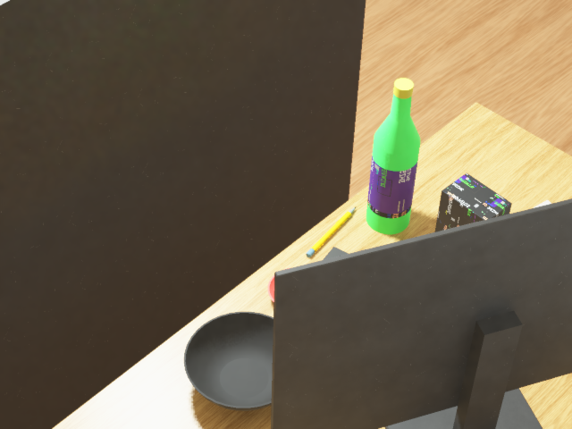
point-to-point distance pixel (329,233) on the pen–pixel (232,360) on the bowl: 0.31 m
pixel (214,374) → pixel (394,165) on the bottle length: 0.44 m
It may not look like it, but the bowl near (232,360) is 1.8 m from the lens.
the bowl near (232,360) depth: 1.8 m
